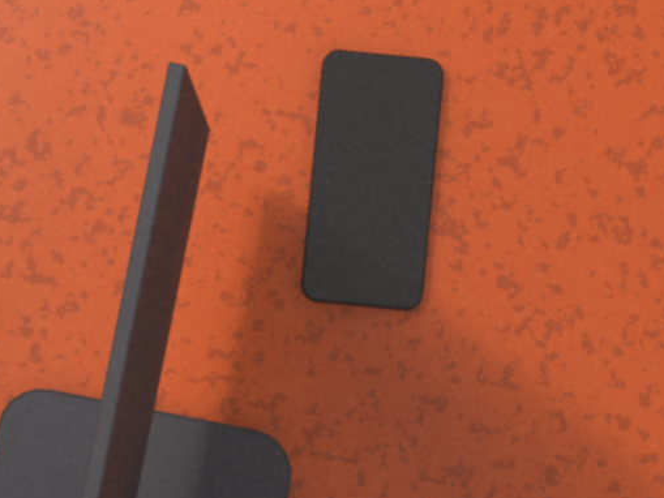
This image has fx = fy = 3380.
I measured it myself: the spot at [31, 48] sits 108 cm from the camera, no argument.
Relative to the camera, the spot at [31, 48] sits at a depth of 108 cm.
